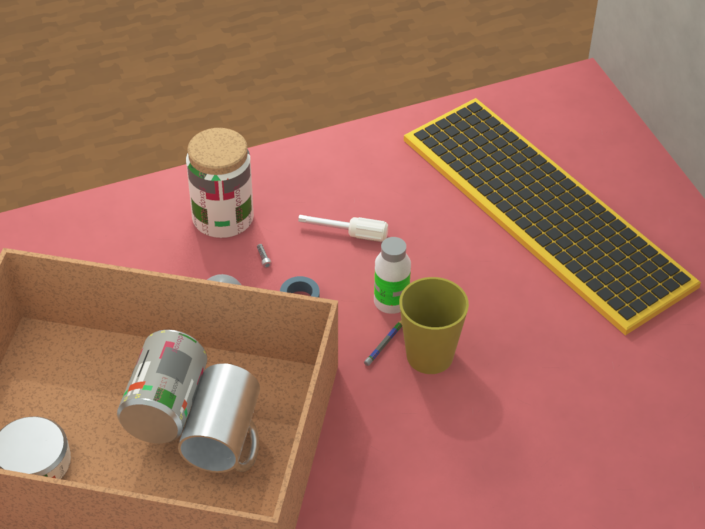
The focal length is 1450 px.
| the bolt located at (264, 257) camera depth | 6 feet |
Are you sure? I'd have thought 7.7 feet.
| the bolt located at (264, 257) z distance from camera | 6 feet |
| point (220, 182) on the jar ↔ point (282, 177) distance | 0.6 feet |
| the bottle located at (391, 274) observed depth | 5.7 feet |
